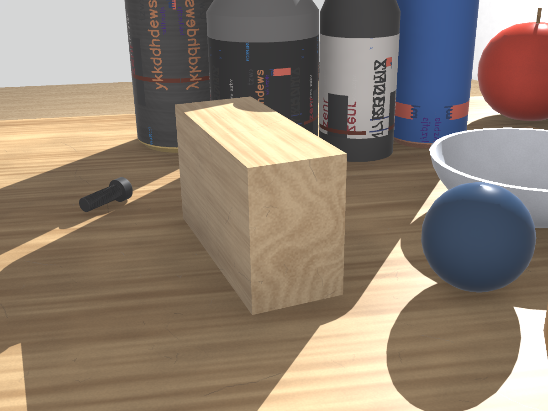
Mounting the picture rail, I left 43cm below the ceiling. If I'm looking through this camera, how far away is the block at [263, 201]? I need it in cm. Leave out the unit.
23.5
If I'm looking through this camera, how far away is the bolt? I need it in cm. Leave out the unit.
34.6
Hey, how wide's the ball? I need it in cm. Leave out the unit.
4.1
